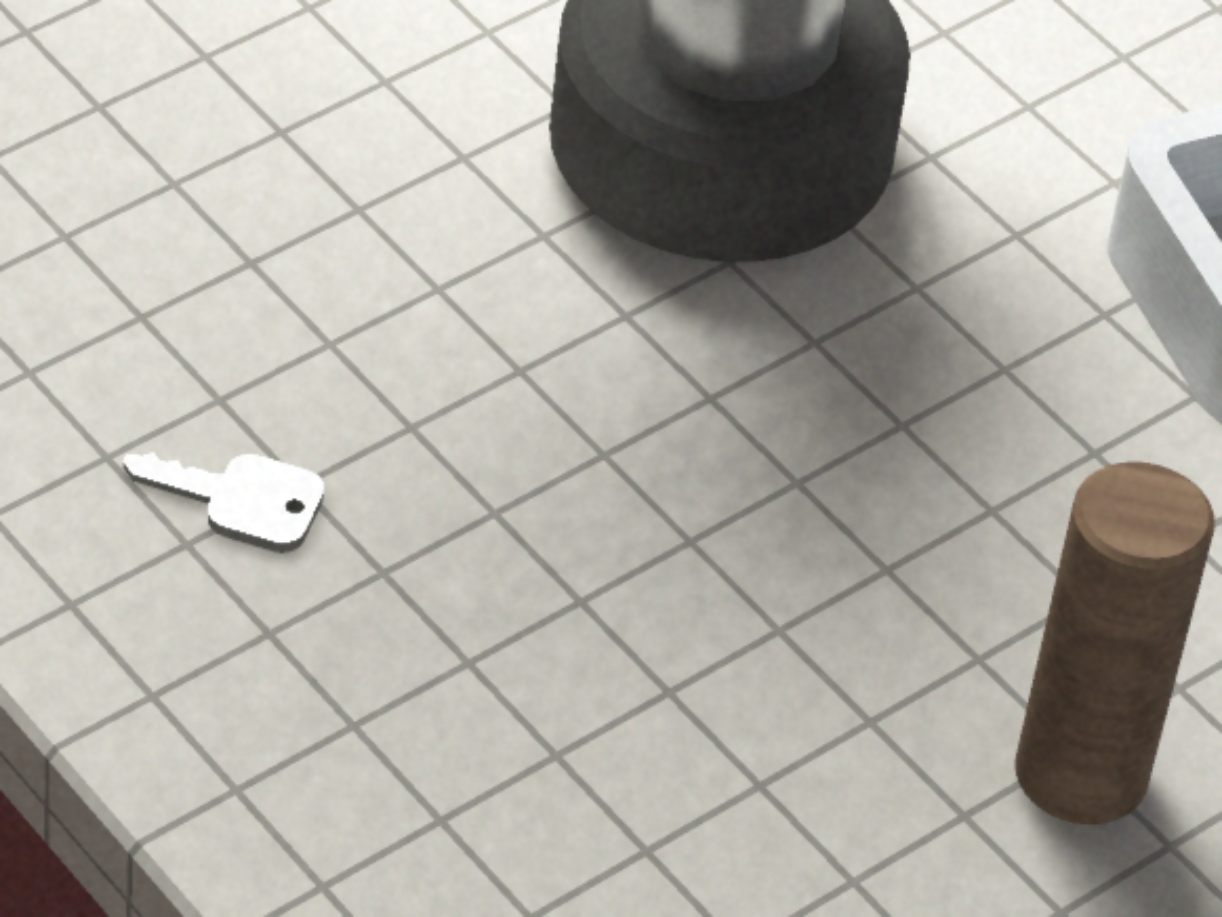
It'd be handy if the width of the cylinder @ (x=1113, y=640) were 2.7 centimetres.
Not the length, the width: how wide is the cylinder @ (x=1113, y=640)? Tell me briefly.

The width of the cylinder @ (x=1113, y=640) is 2.5 centimetres.

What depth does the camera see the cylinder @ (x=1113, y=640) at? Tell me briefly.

Along the camera's viewing axis, the cylinder @ (x=1113, y=640) is 93.9 centimetres out.

